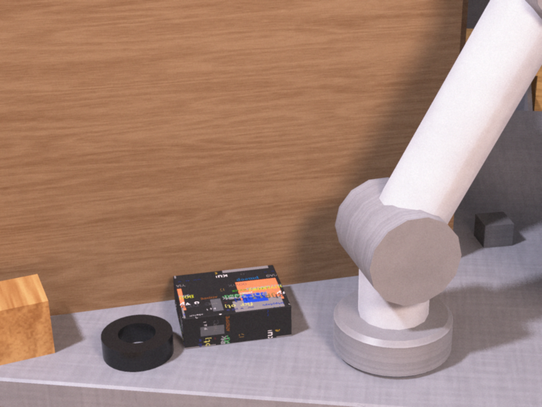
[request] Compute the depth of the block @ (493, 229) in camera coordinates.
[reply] 97.3 centimetres
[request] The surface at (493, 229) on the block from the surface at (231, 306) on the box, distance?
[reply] 30.9 centimetres
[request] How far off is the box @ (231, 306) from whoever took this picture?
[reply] 82.2 centimetres
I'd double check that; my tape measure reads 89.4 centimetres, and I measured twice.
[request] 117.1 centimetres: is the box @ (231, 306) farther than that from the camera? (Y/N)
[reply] N
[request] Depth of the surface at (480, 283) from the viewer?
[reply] 99.4 centimetres
